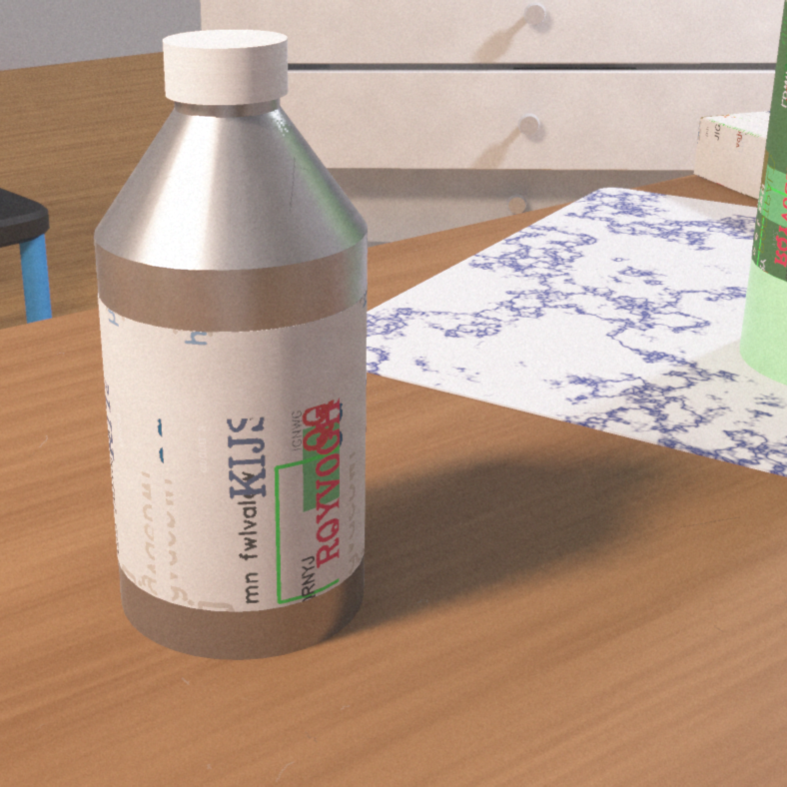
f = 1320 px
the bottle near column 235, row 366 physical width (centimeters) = 6.6
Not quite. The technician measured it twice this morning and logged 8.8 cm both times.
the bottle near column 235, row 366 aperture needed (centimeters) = 8.8
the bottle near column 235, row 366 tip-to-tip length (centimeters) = 21.2
